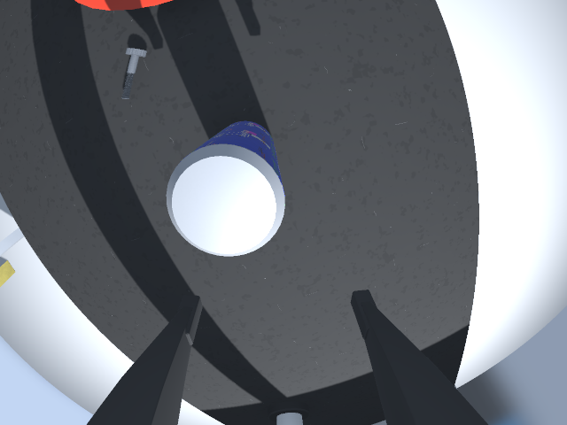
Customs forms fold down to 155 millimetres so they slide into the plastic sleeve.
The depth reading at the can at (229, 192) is 104 millimetres.
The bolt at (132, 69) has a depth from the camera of 177 millimetres.
